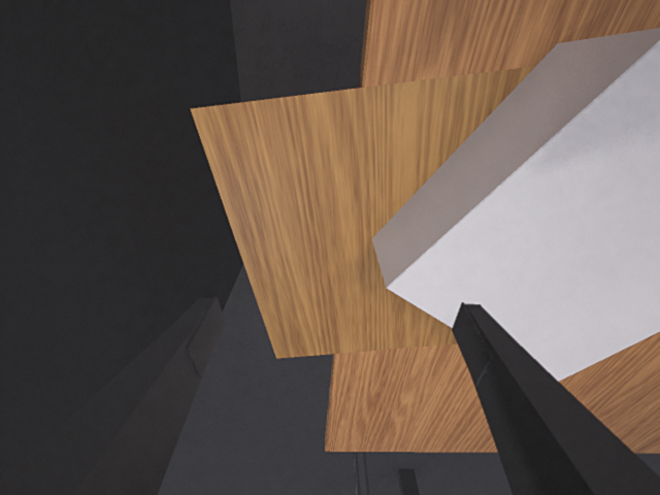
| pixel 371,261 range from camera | 11.3 inches. |
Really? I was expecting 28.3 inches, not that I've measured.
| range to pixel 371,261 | 11.3 inches. |
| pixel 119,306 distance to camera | 16.1 inches. |
